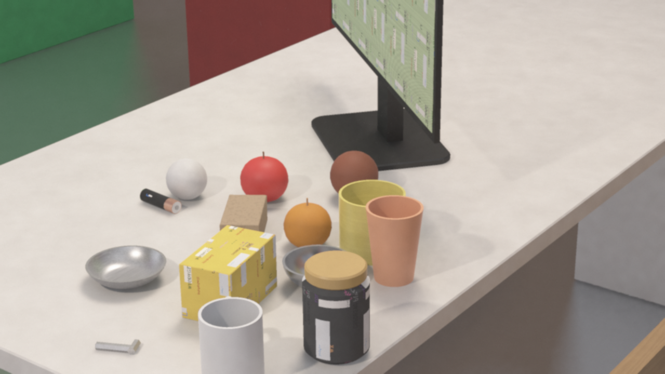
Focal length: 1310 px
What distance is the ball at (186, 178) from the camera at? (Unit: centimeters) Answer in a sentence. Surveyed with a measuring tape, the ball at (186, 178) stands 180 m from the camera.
That 180 m doesn't fit this picture. I'd estimate 177 cm.
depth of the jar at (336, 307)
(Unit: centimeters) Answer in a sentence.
That's 137 cm.
